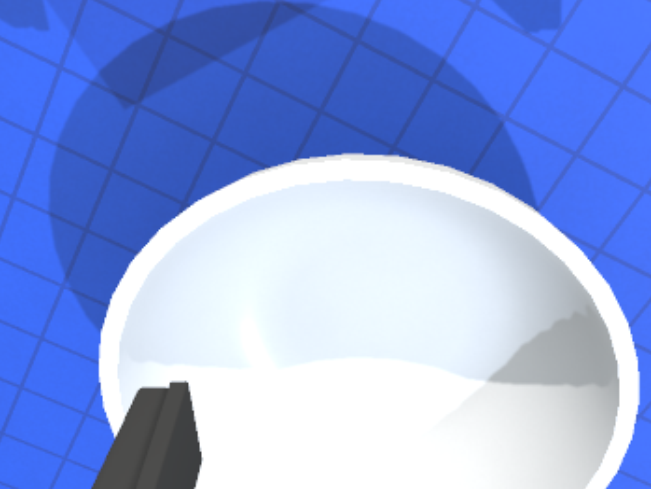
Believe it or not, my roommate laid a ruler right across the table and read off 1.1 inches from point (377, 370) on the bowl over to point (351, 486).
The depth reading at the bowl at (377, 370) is 8.6 inches.
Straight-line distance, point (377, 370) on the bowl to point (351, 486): 1.1 inches.
